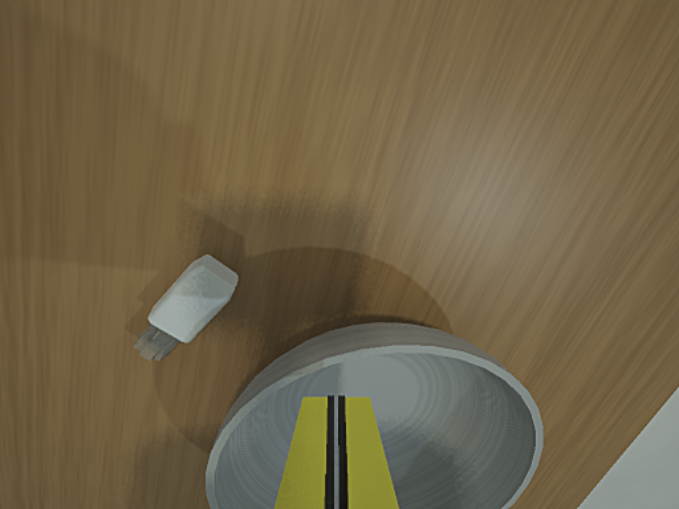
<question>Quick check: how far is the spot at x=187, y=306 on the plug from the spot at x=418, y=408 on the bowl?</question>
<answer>118 mm</answer>
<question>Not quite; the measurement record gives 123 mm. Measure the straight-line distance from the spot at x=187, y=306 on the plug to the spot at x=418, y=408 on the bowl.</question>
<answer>123 mm</answer>
